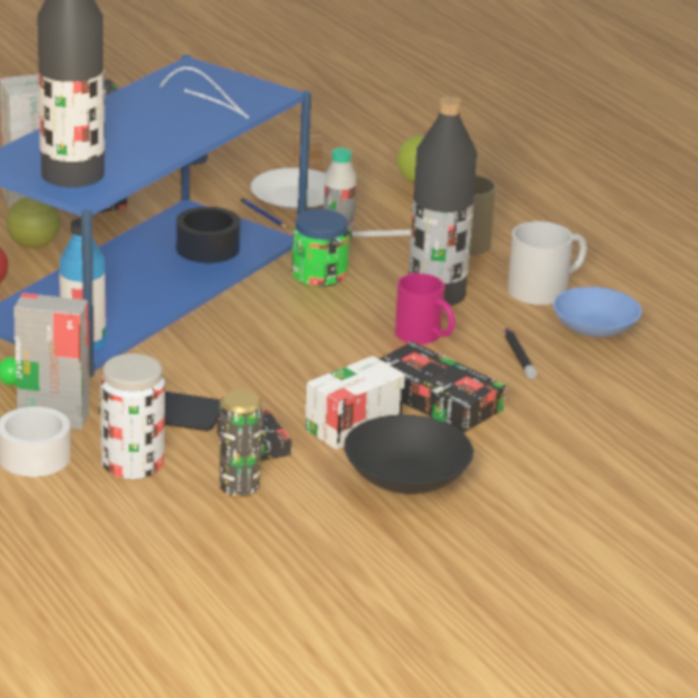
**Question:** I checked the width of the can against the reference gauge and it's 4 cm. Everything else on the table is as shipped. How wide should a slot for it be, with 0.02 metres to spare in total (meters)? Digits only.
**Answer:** 0.06

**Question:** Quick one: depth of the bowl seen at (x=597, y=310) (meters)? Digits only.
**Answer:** 2.62

